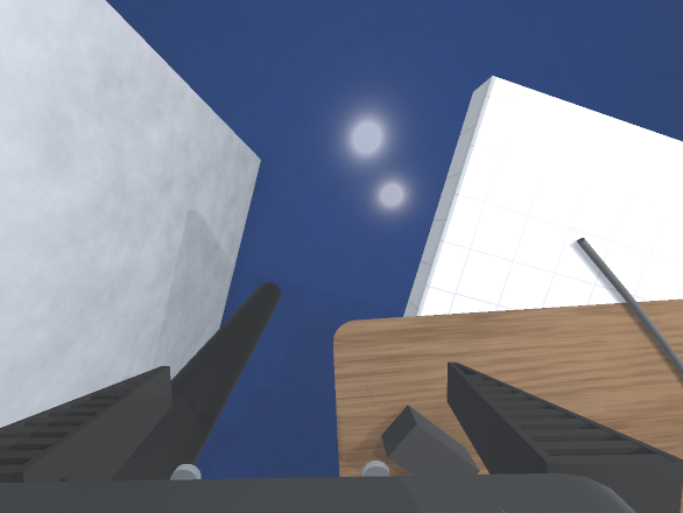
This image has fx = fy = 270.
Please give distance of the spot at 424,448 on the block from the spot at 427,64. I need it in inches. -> approximately 43.4 in
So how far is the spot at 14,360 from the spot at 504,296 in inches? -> approximately 18 in
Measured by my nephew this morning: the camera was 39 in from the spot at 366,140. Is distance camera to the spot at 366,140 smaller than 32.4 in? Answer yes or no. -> no
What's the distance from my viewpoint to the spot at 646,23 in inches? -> approximately 39.9 in
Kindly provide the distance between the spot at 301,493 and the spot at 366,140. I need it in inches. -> approximately 41.7 in
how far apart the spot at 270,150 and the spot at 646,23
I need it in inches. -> approximately 57.4 in
